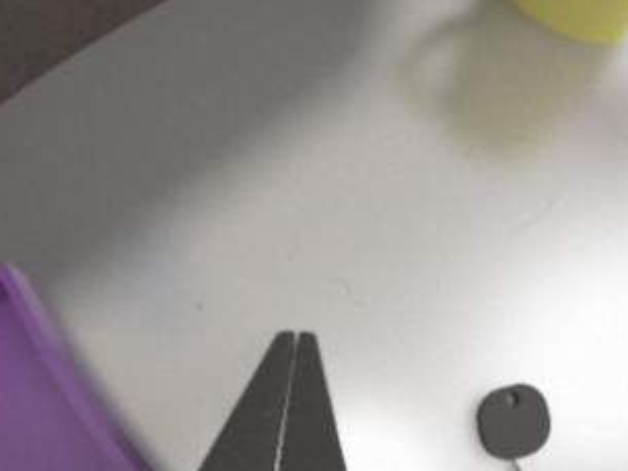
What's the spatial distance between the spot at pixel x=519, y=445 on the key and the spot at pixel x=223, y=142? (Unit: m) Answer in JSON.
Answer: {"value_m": 0.122}
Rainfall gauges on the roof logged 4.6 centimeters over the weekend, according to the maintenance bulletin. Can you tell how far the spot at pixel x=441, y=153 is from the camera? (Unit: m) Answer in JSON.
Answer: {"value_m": 0.147}
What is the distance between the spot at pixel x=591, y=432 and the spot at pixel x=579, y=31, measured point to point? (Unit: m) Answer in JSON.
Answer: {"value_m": 0.163}
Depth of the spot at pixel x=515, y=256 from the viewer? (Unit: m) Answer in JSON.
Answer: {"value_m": 0.134}
